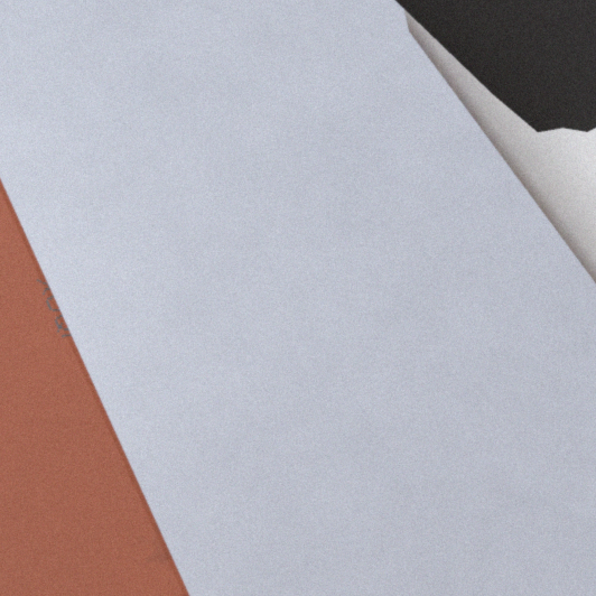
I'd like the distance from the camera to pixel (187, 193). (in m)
It's 1.76 metres away.
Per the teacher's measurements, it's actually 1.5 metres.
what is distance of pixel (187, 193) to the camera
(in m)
That's 1.5 metres.
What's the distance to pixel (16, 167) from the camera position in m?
The depth is 1.5 metres.
